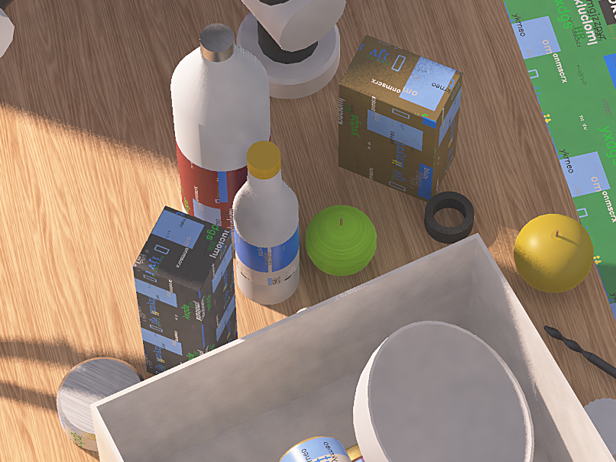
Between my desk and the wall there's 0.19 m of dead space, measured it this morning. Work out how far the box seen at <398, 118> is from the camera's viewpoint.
2.46 m
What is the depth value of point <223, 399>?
2.39 m
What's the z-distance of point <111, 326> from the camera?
2.5 m
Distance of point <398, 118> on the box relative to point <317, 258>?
0.15 m
